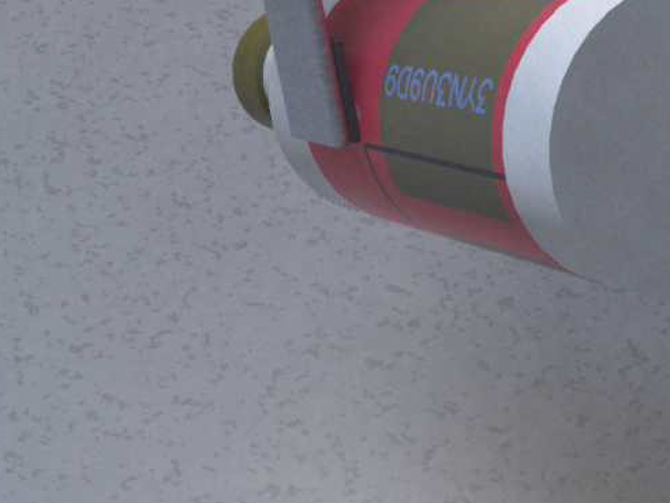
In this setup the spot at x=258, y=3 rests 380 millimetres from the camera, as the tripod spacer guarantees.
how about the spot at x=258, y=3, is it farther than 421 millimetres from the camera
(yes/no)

no

